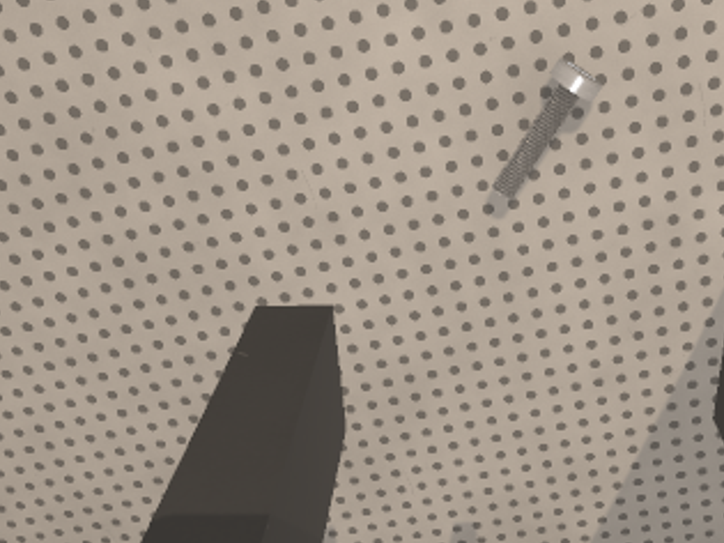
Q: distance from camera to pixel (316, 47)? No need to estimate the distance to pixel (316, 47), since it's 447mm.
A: 447mm
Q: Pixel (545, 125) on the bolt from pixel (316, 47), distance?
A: 135mm
